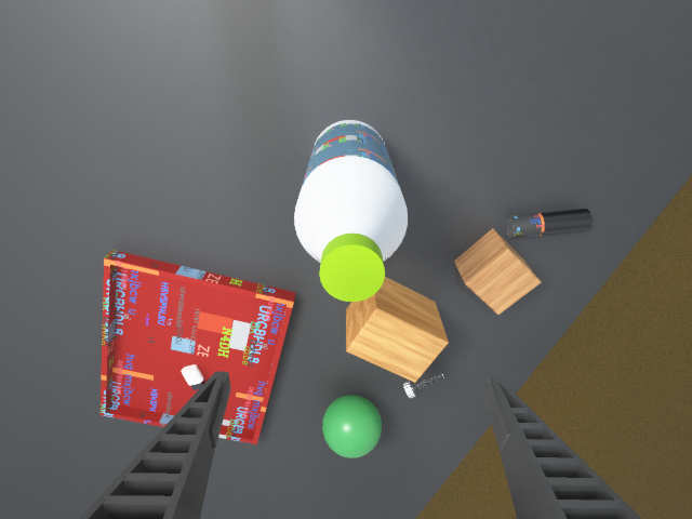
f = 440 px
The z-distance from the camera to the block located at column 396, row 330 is 388 mm.
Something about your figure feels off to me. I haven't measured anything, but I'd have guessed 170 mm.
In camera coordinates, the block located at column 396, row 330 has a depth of 388 mm.
